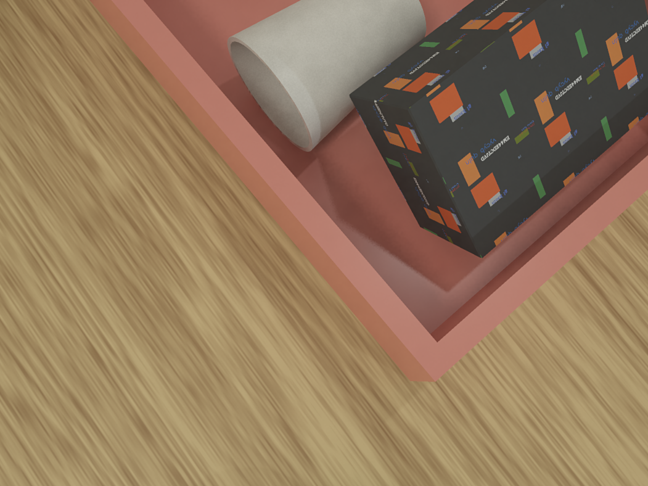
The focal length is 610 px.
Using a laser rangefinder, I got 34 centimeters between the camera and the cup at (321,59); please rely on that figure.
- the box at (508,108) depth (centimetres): 32
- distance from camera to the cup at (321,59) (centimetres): 34
